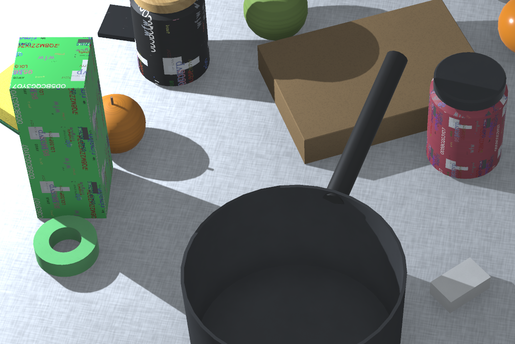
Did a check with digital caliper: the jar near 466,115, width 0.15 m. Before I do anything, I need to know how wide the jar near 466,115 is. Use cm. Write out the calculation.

Physical size: about 15.0 cm (as stated)
No estimate is needed, so the answer is 15.0 cm.
